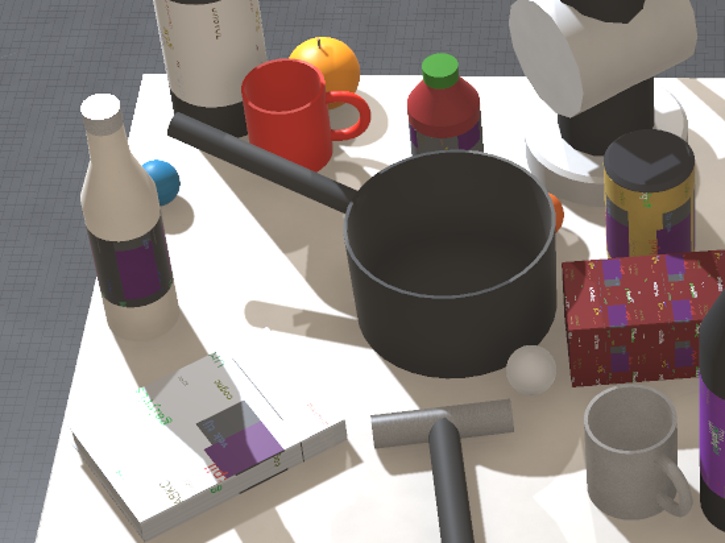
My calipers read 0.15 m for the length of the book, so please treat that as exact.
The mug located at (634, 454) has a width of 0.06 m.
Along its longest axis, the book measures 0.15 m.
